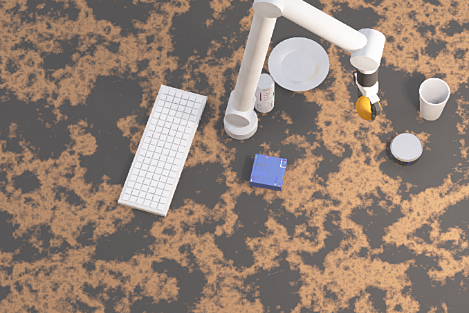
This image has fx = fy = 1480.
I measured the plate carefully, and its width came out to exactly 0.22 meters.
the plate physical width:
0.22 meters.
